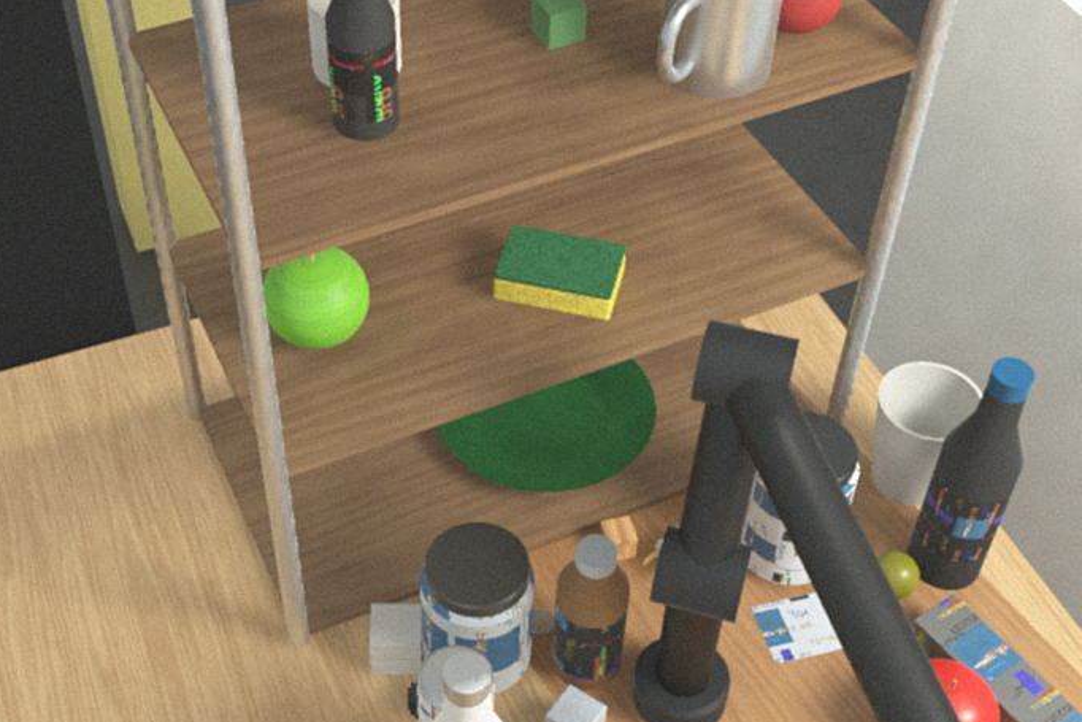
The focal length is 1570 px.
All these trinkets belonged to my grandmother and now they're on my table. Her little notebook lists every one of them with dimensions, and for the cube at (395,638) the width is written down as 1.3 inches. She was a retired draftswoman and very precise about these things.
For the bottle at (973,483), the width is 1.9 inches.
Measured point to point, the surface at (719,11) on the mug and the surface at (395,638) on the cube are 17.6 inches apart.
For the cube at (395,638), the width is 1.3 inches.
